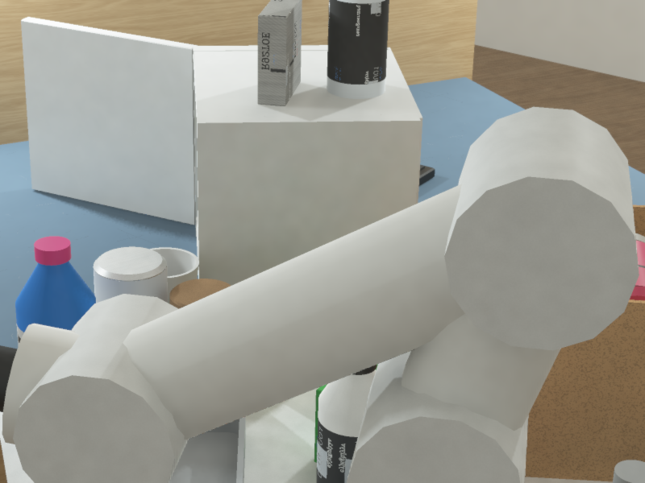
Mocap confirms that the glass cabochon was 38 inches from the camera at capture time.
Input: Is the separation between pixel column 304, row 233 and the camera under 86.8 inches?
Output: yes
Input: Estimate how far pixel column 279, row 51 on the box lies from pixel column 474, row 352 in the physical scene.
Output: roughly 23.4 inches
